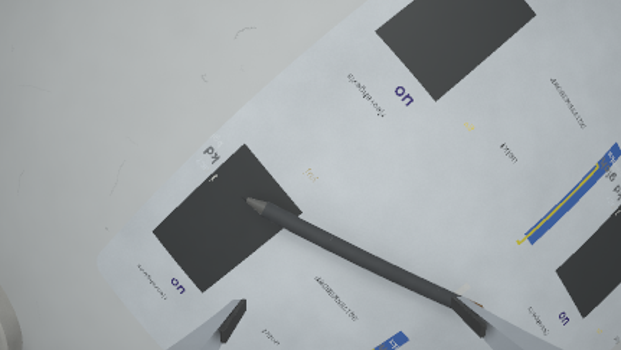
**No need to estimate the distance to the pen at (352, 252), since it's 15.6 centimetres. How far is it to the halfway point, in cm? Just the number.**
7.8

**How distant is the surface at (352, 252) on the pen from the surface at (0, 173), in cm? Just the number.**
24

